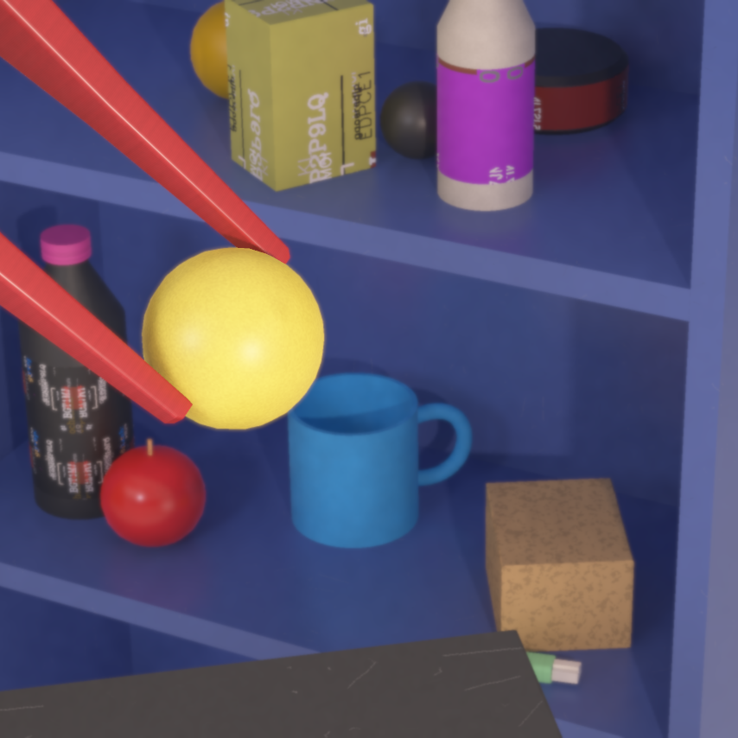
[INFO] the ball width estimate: 4 cm
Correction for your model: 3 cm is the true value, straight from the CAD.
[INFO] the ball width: 3 cm
